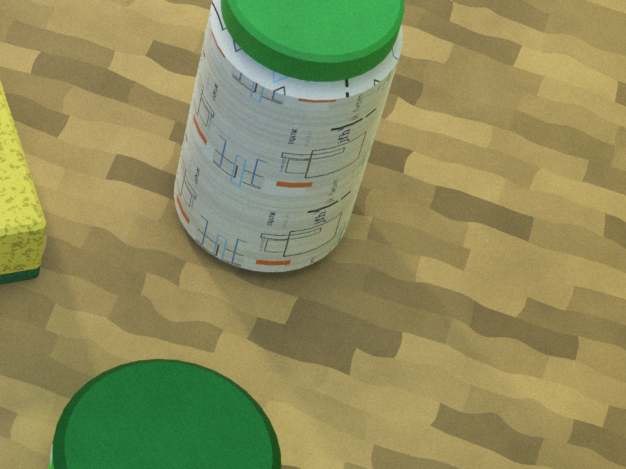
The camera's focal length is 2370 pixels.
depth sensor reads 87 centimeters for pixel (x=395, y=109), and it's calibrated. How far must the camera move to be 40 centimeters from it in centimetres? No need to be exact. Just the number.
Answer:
47
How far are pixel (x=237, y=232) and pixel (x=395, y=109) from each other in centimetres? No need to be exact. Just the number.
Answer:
10
